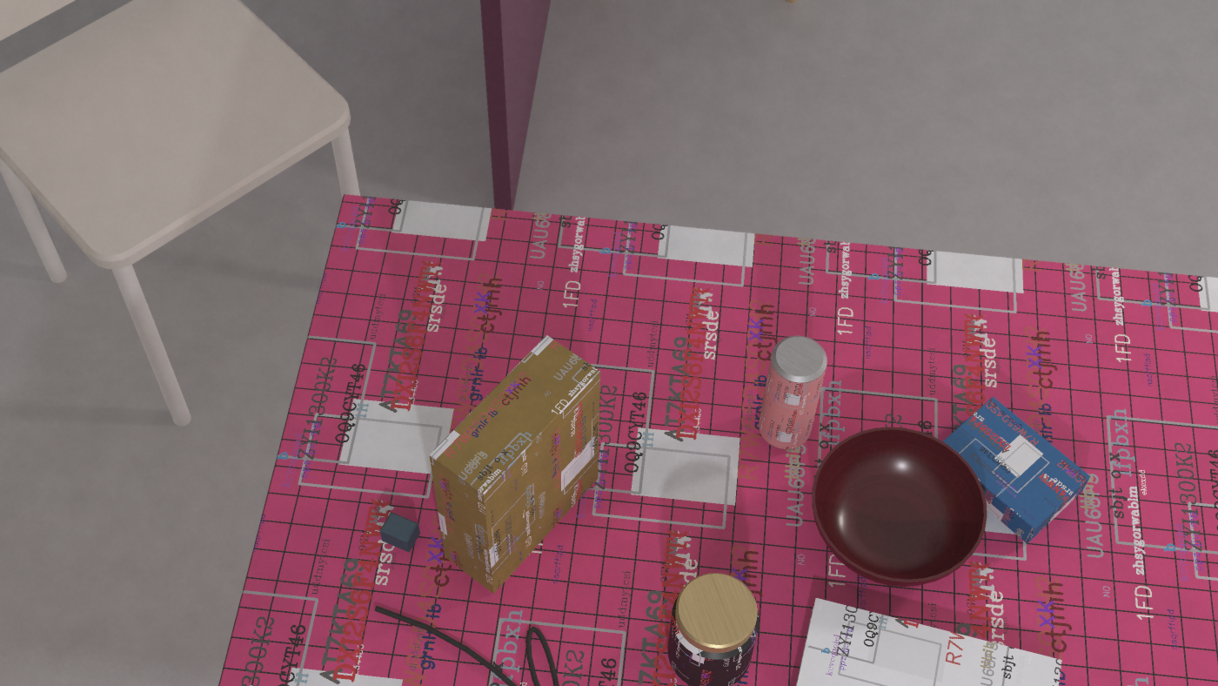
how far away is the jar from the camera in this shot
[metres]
1.4

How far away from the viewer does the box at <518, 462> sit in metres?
1.38

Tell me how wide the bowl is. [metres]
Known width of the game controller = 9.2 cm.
0.16

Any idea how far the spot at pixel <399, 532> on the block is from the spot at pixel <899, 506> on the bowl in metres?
0.49

